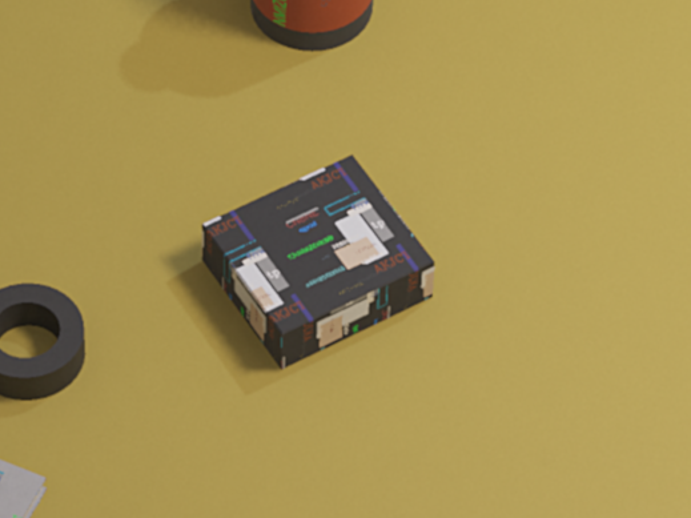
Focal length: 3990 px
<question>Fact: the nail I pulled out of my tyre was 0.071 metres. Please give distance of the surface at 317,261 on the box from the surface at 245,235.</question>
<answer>0.04 metres</answer>
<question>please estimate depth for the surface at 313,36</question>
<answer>1.98 metres</answer>
